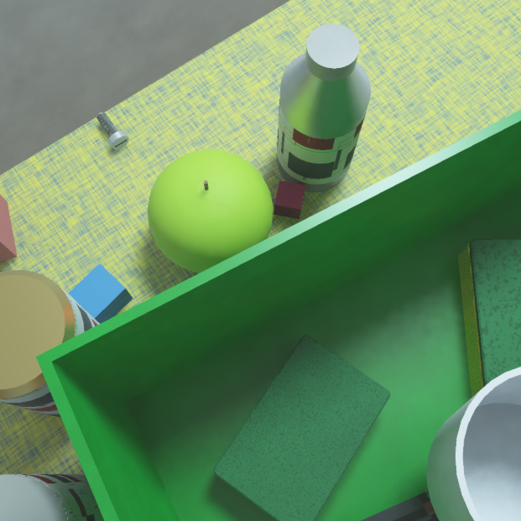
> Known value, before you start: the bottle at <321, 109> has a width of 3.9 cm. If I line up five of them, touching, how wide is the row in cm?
19.5 cm
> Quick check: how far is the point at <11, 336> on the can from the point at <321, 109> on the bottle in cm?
About 15.4 cm
